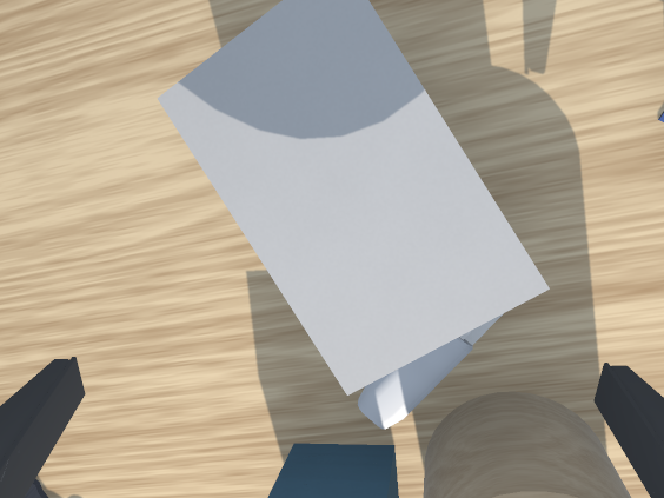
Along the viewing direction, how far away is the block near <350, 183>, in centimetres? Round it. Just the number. 11
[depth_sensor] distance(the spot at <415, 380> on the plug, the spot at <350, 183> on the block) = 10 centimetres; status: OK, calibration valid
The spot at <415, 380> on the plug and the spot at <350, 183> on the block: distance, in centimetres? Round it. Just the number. 10
